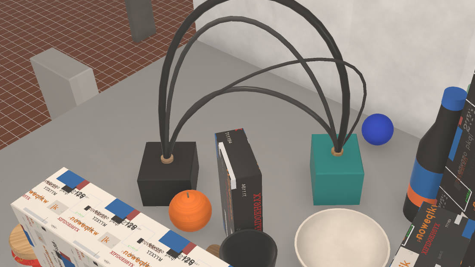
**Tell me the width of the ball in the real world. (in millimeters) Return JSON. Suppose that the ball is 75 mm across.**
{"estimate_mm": 75}

